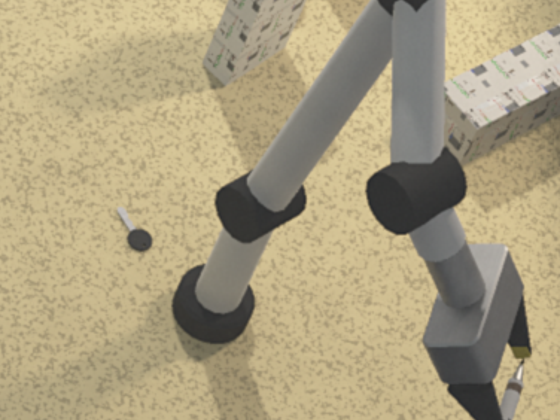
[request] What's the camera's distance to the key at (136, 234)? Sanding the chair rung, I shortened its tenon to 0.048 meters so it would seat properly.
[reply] about 3.88 meters
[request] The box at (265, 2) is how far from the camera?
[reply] about 3.93 meters
